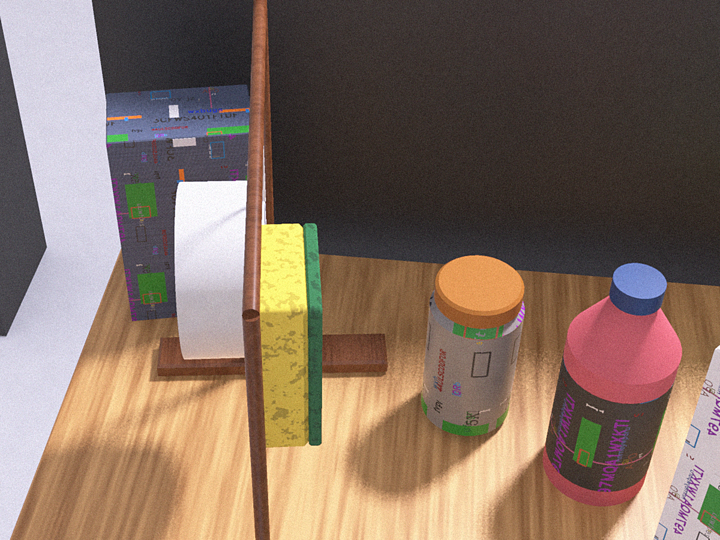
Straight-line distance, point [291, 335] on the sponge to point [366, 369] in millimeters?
338

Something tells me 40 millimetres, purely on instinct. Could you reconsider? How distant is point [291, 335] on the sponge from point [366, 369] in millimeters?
338

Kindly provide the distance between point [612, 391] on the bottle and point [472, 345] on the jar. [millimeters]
92

